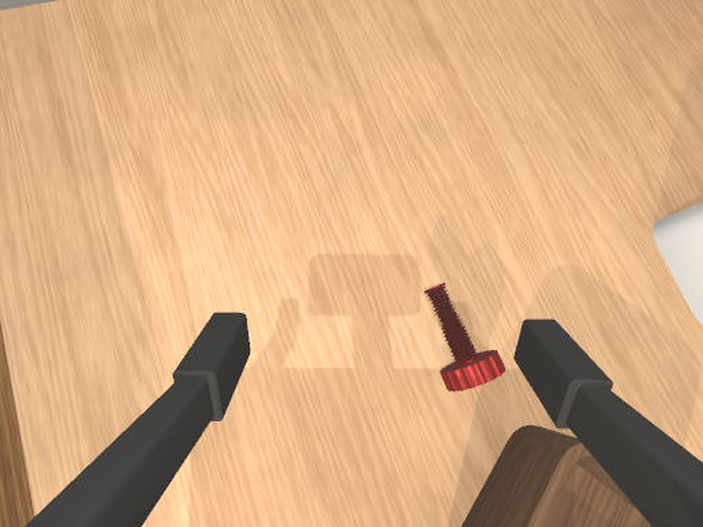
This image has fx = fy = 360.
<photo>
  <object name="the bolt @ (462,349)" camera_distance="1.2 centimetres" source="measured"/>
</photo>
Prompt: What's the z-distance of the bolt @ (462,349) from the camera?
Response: 1.2 centimetres can't be right. It looks like about 22.4 centimetres.

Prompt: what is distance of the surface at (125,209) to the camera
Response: Approximately 24.9 centimetres

